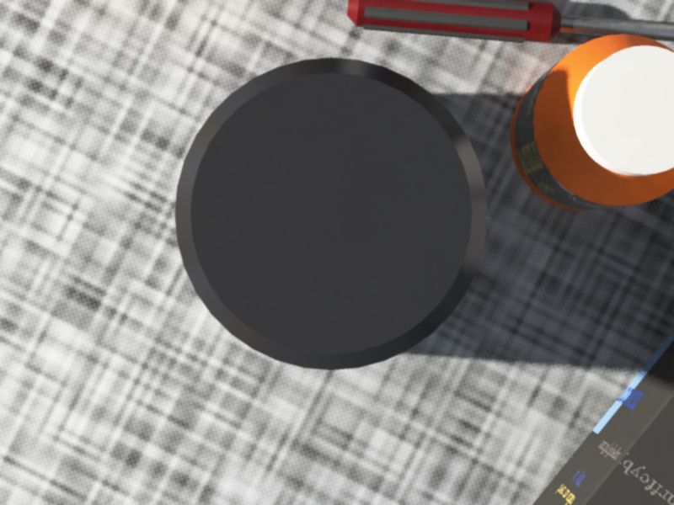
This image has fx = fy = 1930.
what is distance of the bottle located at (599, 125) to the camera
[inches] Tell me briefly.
I'd say 17.7 in.
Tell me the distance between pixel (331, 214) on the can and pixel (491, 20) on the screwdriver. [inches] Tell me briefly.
Straight line: 4.8 in.
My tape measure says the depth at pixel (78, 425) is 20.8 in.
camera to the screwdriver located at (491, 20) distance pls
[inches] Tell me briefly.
20.3 in from the camera.
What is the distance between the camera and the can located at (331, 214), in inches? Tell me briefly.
16.7 in.
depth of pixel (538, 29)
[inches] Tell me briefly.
The camera is 20.4 in from pixel (538, 29).
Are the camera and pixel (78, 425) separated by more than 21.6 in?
no
